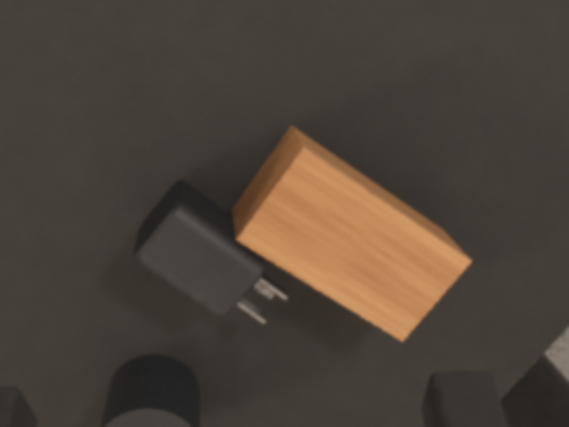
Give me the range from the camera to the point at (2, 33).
Approximately 22.8 centimetres.
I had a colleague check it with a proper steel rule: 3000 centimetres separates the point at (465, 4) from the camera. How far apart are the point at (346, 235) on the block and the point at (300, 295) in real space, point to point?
Approximately 5.3 centimetres.
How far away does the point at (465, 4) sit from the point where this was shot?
That 3000 centimetres doesn't fit this picture. I'd estimate 24.5 centimetres.
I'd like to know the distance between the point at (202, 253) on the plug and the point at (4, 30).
Approximately 10.3 centimetres.
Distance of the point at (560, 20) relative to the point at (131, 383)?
Approximately 21.3 centimetres.
